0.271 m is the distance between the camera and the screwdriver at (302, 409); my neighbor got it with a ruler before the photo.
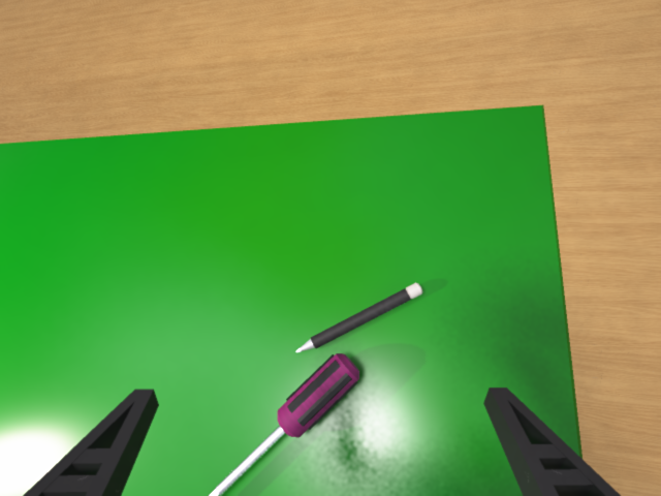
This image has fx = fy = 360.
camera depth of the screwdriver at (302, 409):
0.271 m
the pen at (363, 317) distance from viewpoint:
0.302 m
